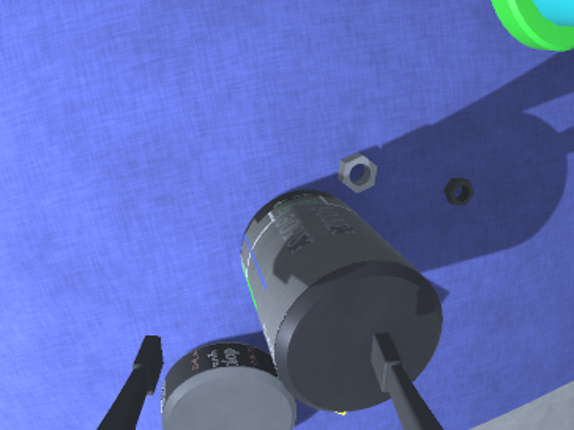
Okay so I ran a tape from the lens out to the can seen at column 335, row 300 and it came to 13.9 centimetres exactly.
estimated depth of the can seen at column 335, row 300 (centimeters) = 13.9
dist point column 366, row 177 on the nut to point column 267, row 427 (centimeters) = 12.6
